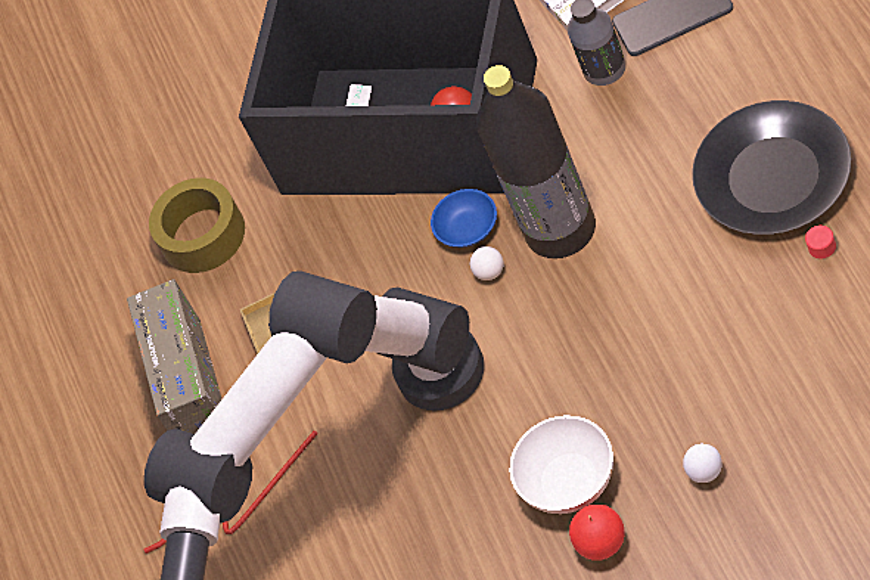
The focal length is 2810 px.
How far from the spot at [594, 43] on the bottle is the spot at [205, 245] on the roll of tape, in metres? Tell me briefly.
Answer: 0.53 metres or so.
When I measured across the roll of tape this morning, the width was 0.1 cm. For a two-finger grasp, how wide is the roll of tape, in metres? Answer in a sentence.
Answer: 0.1 cm can't be right. It looks like about 0.1 metres.
